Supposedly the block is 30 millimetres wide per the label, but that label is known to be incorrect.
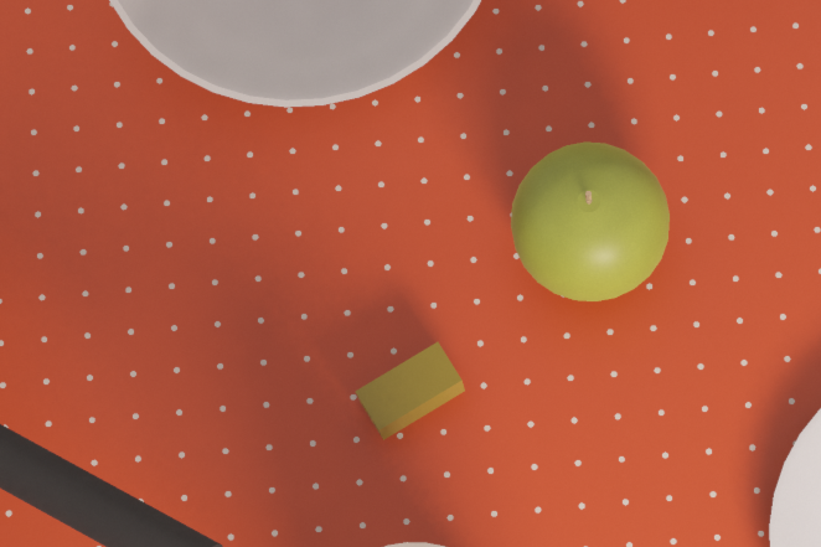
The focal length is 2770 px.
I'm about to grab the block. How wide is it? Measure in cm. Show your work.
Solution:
Depth ≈ 116.4 cm
Opposite edges: (397, 367), (425, 414)
Apparent size = √((425 - 397)² + (414 - 367)²) = 55 px
Physical size = depth · apparent size / focal length = 116.4 · 55 / 2770 = 2.3 cm
